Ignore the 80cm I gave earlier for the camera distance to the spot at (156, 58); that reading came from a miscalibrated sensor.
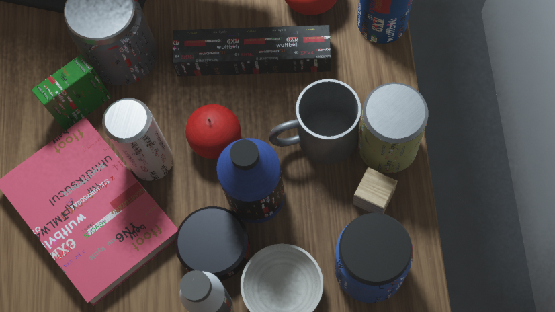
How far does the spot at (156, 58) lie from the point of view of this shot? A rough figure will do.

99cm

